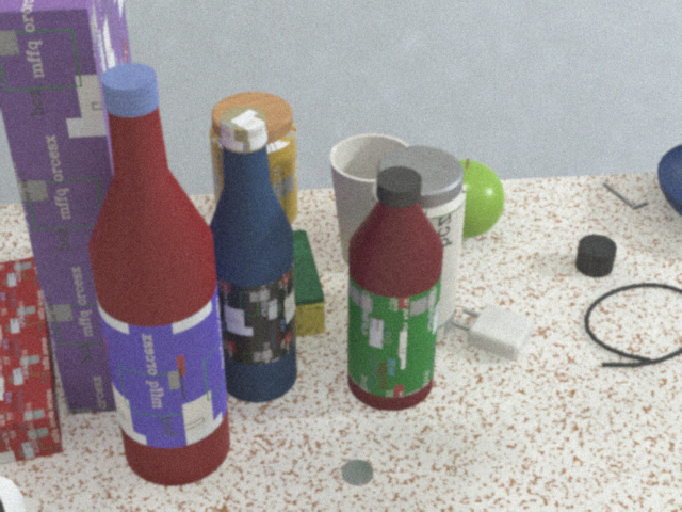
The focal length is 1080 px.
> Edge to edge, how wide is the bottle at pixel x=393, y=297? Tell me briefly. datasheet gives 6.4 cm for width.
6.4 cm, going by the figure you gave.
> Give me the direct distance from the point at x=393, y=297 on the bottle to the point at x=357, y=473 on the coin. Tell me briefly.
It comes to 12.8 cm.
